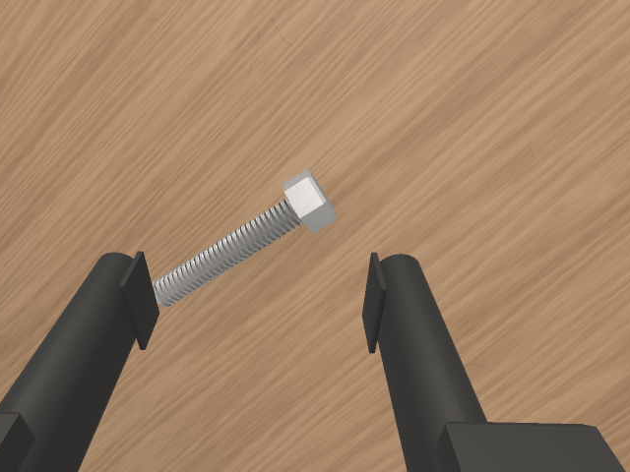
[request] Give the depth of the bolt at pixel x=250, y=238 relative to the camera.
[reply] 0.184m
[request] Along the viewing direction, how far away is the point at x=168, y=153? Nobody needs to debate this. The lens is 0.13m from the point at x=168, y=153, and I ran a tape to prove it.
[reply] 0.13m
